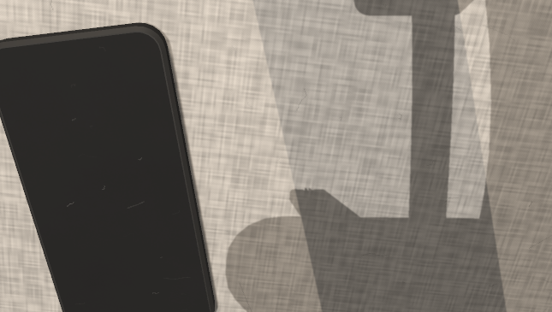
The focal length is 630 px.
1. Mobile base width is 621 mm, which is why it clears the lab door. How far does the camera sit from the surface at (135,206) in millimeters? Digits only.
266
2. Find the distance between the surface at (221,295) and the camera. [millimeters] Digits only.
300
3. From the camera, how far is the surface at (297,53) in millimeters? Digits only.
247
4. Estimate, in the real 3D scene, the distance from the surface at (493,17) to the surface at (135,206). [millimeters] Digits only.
163
